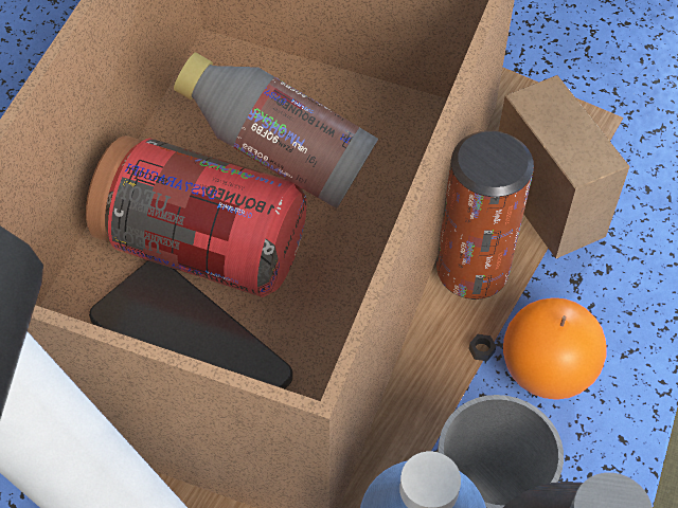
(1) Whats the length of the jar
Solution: Approx. 15 centimeters.
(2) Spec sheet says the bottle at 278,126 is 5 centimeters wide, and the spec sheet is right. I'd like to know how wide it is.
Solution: 5 centimeters.
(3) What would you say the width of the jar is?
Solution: Approx. 8 centimeters.
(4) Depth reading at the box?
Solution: Approx. 77 centimeters.
